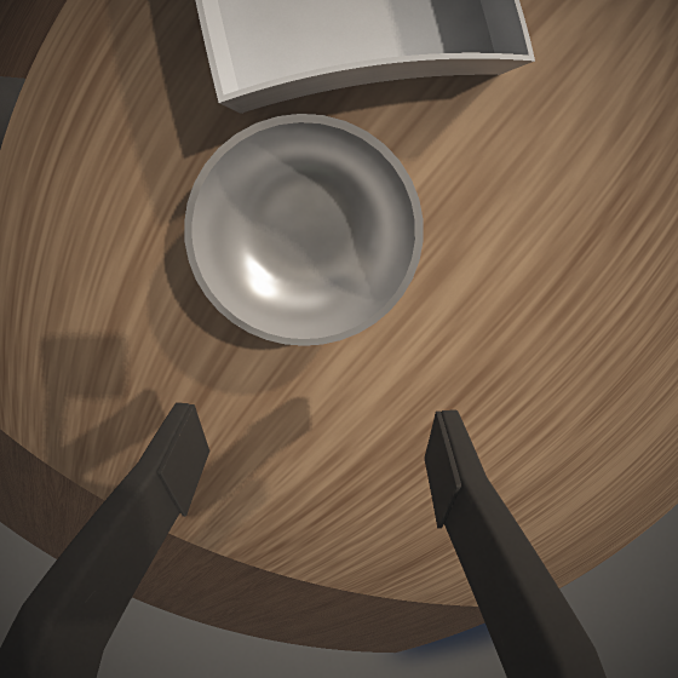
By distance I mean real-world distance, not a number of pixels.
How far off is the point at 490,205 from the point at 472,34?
7.8 cm.

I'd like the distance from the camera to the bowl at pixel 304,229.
13.7 cm.

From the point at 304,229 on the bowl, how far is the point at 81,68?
14 cm.

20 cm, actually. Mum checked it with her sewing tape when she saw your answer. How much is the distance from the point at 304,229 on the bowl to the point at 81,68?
20 cm.

